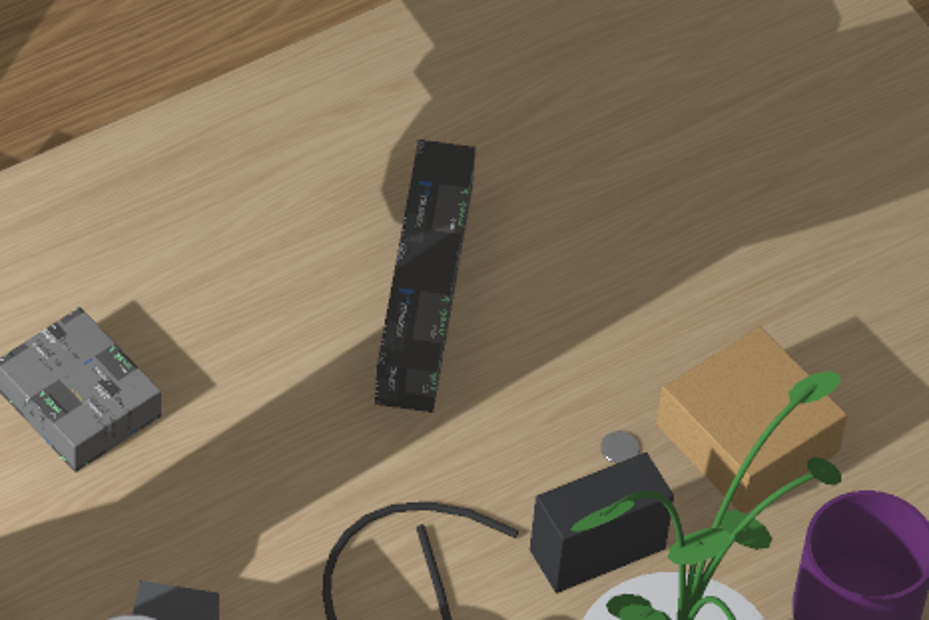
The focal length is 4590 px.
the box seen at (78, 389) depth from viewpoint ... 3 meters
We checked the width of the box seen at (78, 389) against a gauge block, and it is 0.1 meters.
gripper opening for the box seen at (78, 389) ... 0.1 meters
